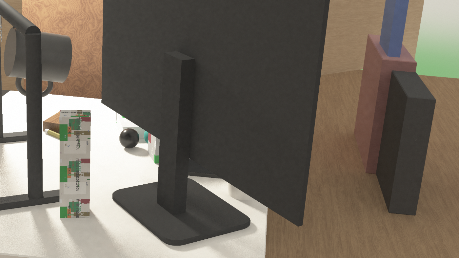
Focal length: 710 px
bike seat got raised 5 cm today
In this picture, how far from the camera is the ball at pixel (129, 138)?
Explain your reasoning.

True size ≈ 4.2 cm
Endpoints: (119, 138), (139, 138)
Apparent size = 139 − 119 = 20 px
Distance from the camera = focal length × true size / apparent size = 710 × 4.2 / 20 = 149.1 cm
